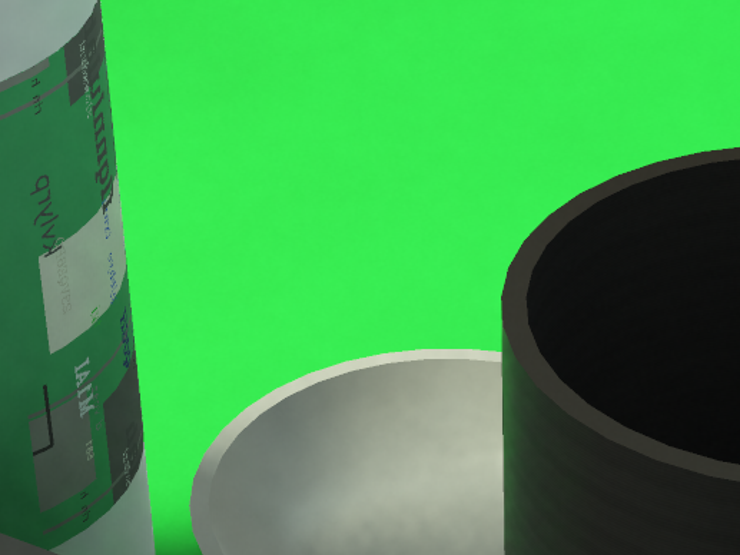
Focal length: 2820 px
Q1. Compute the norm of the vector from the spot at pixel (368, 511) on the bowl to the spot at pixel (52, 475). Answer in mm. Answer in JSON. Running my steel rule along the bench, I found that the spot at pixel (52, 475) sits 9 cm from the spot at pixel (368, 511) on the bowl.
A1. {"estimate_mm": 90}

